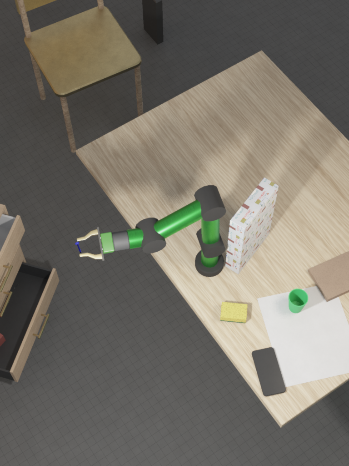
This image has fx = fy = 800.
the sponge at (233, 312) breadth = 0.09 metres.
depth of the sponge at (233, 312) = 2.65 metres.
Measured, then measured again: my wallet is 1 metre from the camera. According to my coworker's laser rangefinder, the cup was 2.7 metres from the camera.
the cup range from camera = 2.7 metres.
